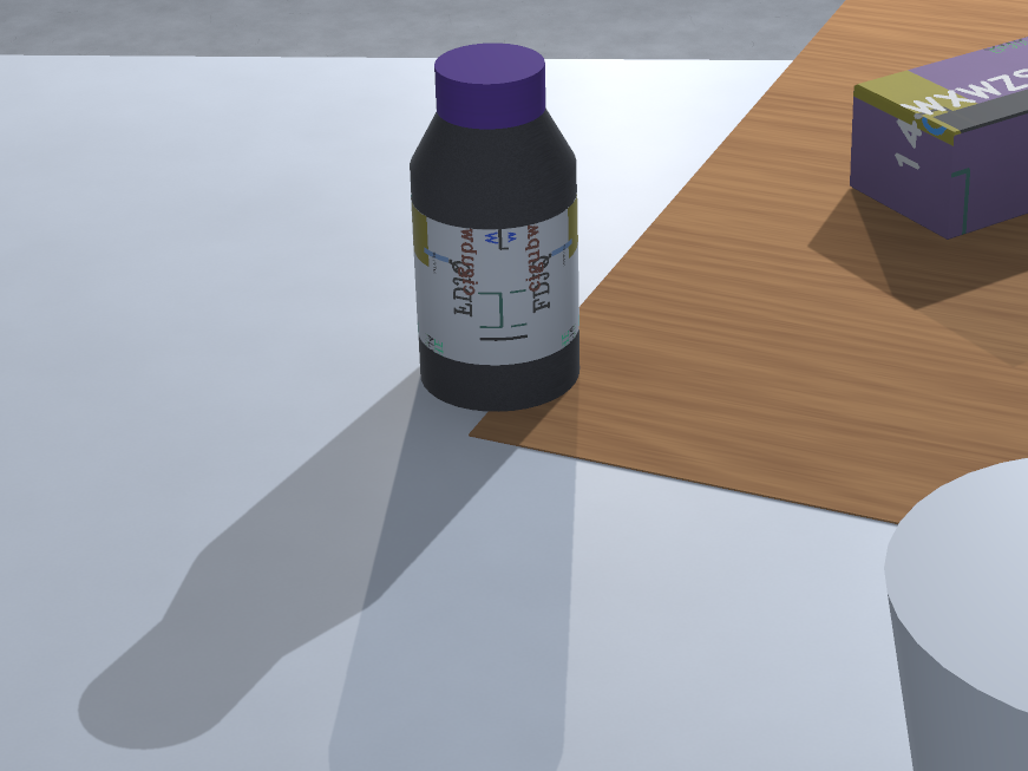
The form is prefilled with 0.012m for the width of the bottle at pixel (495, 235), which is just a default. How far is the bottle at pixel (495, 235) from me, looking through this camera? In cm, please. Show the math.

Actual size ≈ 4.5 cm
Edges: (413, 229), (577, 225)
Size in pixels = √((577 - 413)² + (229 - 225)²) = 164 px
Focal length ≈ 2270 px
Depth = focal length × actual size / size in pixels = 2270 × 4.5 / 164 = 62.3 cm
